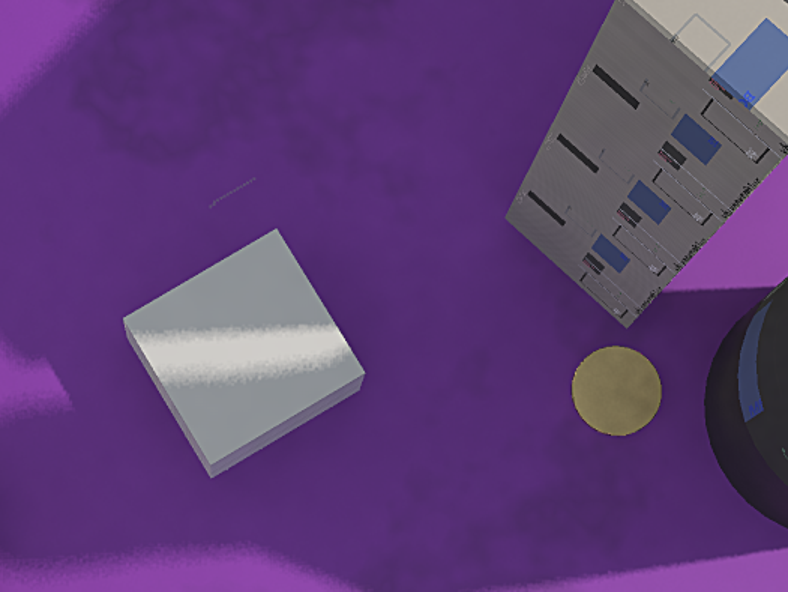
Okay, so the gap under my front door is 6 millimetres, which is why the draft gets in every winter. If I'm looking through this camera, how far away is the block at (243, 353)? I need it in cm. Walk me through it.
True span ≈ 4.1 cm
Edges: (165, 399), (322, 305)
Span in pixels = √((322 - 165)² + (399 - 305)²) = 183 px
Focal length ≈ 2520 px
Depth = focal length · true span / span in pixels = 2520 · 4.1 / 183 = 56.5 cm
